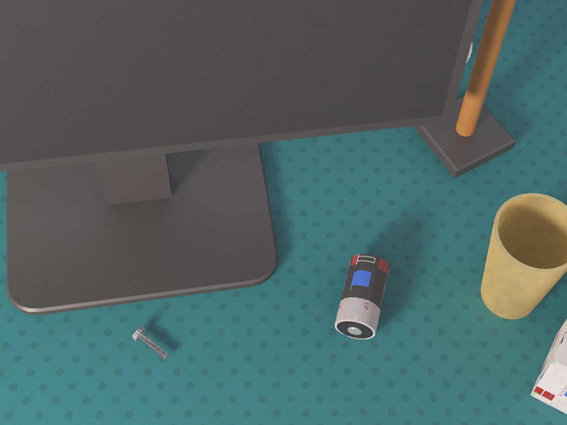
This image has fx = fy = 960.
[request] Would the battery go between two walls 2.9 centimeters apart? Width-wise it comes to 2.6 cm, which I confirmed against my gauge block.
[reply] Yes.
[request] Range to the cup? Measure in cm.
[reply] 63.5 centimeters.
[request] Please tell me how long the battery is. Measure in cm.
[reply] 5.5 centimeters.
